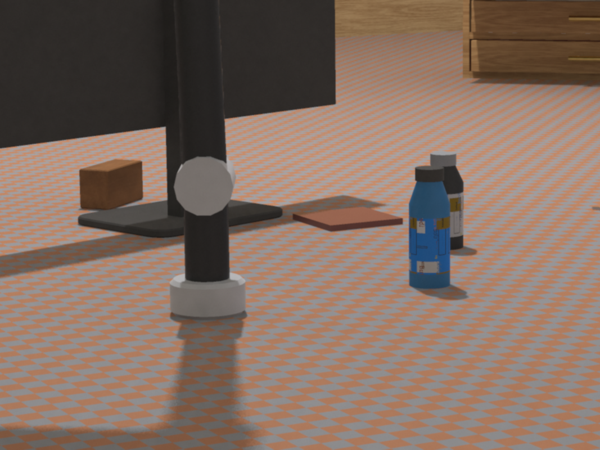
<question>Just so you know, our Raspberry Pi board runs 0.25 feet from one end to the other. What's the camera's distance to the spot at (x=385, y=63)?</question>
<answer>About 15 feet from the camera.</answer>
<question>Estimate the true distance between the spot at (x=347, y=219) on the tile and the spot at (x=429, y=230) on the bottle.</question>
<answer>That's roughly 1.3 feet.</answer>
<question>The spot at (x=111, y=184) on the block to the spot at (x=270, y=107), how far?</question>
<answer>Just about 0.7 feet.</answer>
